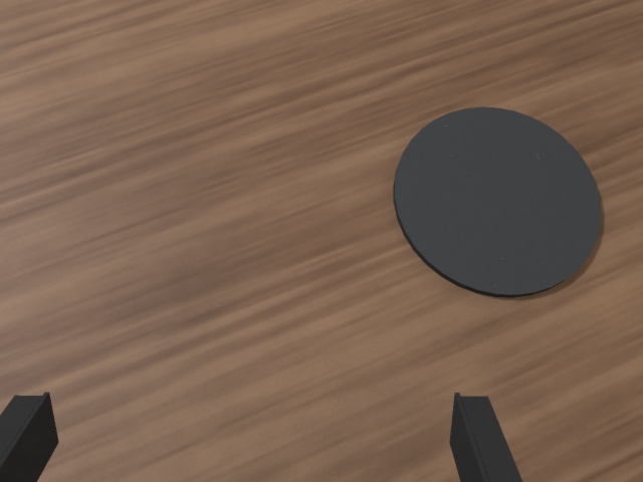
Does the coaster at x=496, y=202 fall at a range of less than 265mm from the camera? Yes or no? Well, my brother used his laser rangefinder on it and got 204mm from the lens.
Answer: Yes
